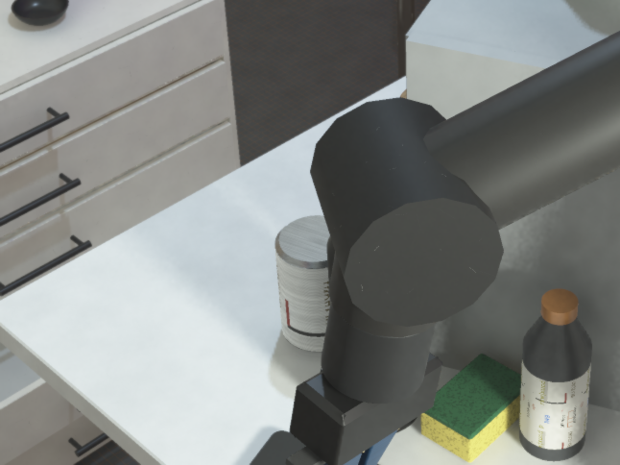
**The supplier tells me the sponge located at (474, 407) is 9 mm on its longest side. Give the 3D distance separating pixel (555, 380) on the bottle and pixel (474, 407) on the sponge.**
Roughly 9cm in a straight line.

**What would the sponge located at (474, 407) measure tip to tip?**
It looks closer to 9cm, so I'd double-check that 9 mm.

